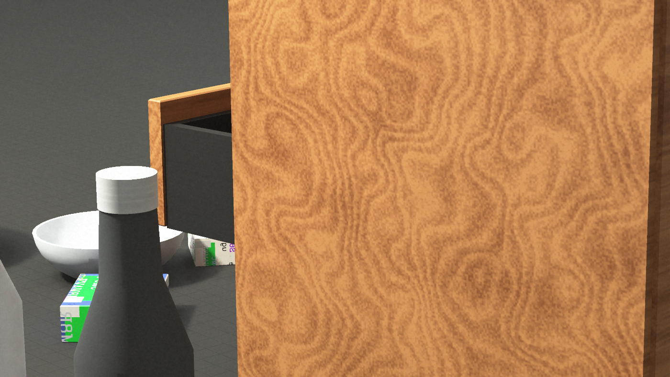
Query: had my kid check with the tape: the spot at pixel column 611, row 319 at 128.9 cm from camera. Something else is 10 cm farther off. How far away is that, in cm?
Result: That comes to 138.9 cm.
